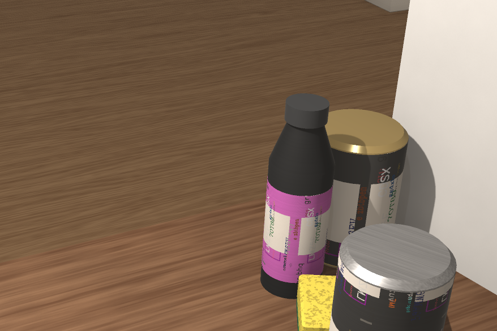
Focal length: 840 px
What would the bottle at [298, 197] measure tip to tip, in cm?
Roughly 15.5 cm.

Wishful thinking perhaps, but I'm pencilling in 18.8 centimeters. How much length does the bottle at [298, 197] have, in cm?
Roughly 15.5 cm.

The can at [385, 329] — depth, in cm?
Roughly 46.3 cm.

